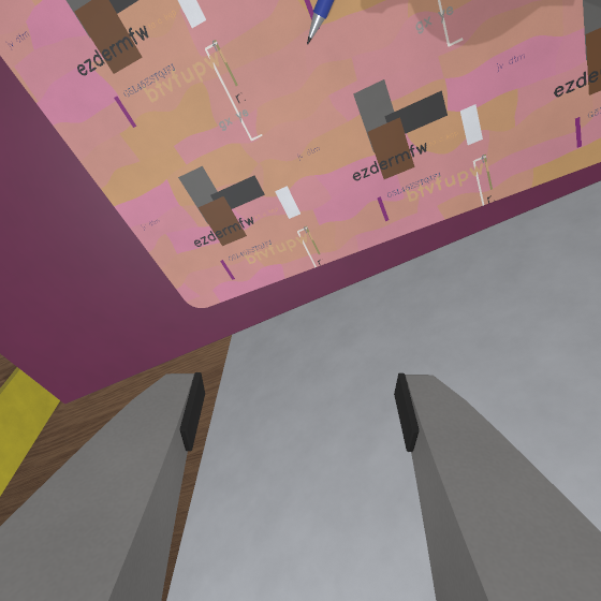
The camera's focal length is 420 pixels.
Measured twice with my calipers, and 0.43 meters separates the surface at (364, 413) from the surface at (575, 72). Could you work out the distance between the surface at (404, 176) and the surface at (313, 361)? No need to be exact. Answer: approximately 0.44 meters
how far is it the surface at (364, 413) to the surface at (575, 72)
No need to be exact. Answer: 0.43 meters
